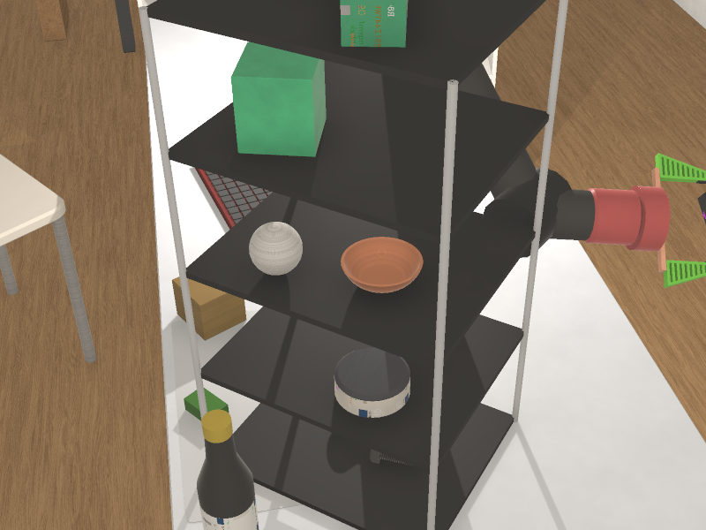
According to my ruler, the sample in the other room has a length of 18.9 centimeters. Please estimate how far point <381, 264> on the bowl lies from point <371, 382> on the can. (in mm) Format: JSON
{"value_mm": 132}

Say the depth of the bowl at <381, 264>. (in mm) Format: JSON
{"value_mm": 1075}

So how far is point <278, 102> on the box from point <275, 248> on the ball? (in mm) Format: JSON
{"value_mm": 163}

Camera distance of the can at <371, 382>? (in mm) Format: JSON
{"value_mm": 1099}

